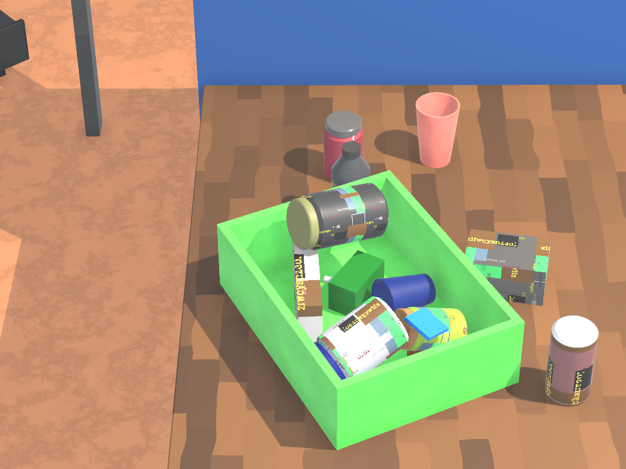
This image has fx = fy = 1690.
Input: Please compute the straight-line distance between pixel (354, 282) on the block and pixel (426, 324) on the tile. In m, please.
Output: About 0.18 metres
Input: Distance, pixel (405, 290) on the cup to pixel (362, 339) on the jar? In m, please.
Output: About 0.18 metres
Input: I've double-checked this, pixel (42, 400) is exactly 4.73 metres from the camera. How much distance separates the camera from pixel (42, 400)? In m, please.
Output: 4.73 metres
